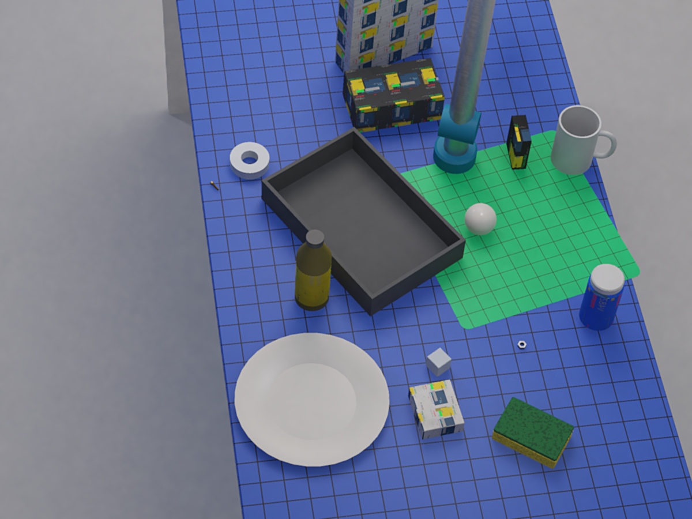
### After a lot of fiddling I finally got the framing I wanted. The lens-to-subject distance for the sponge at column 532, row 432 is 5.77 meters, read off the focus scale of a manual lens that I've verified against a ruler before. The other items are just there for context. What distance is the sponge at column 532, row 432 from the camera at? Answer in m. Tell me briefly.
Depth: 5.77 meters.

